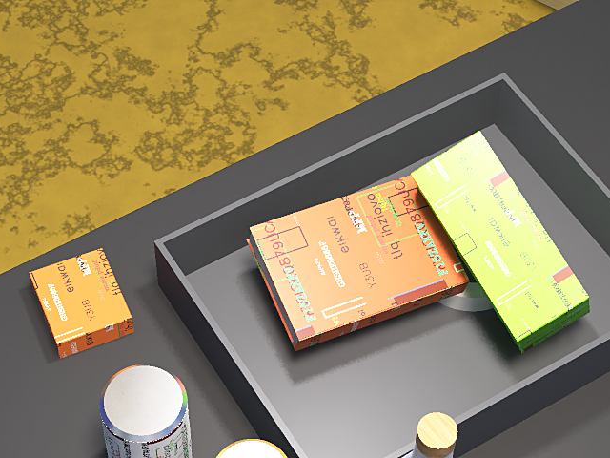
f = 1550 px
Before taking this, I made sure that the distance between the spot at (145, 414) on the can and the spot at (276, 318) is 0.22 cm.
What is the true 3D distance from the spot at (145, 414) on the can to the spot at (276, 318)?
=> I think there's been a mix-up: it looks like 0.22 m, not 0.22 cm.
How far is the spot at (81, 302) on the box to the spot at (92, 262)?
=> Around 0.05 m, point to point.
